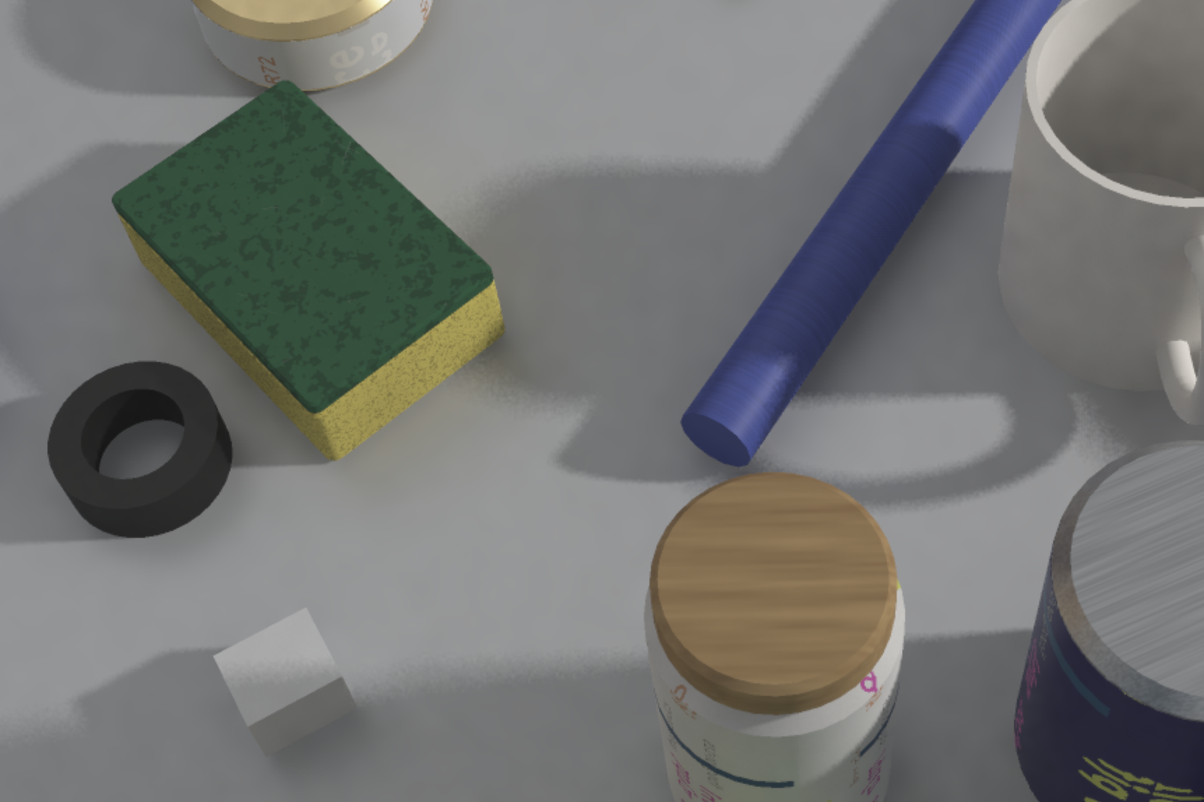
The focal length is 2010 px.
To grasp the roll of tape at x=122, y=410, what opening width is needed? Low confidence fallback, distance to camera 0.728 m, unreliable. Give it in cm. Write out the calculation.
Distance ~ 61.3 cm
Opposite edges: (63, 488), (217, 411)
Apparent size = sqrt((217 - 63)**2 + (488 - 411)**2) = 172 px
Actual size = distance * apparent size / focal length = 61.3 * 172 / 2010 = 5.2 cm
